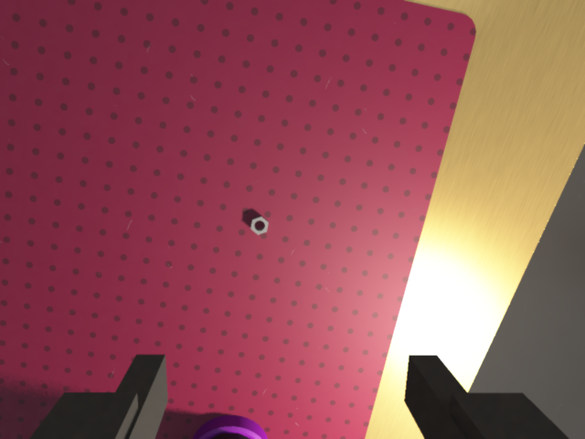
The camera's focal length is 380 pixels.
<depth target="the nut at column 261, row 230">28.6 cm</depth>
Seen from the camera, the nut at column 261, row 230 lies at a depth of 28.6 cm.
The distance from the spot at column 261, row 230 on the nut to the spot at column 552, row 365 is 112.5 cm.
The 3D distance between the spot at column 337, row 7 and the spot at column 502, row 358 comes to 106.7 cm.
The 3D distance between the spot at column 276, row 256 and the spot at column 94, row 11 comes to 21.3 cm.
